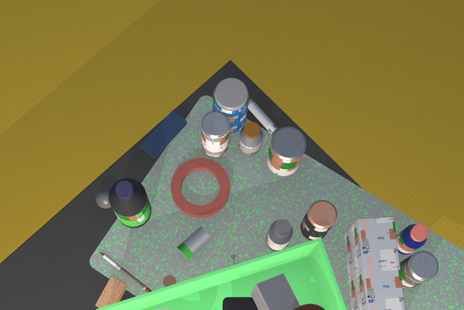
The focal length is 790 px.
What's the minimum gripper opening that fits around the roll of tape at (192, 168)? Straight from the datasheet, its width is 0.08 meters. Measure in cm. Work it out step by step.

Actual size = 8.0 cm (your figure)
No estimate is needed, so the answer is 8.0 cm.
